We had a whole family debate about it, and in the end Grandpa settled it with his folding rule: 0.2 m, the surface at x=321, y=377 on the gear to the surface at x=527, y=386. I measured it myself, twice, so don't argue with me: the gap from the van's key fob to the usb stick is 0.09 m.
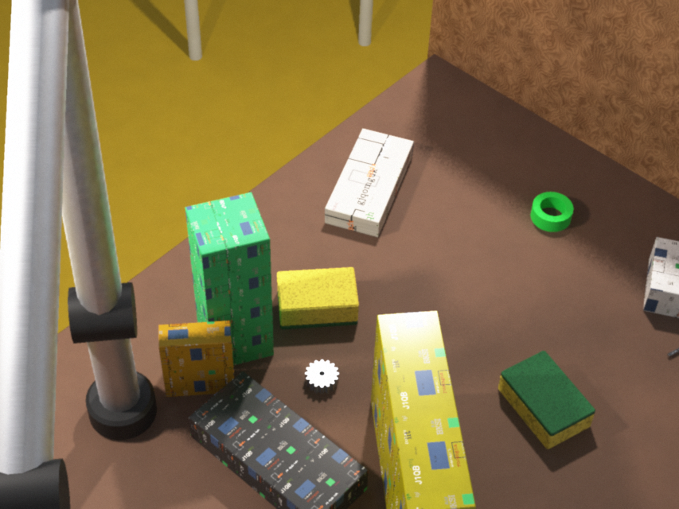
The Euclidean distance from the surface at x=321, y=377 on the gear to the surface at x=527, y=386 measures 0.2 m.
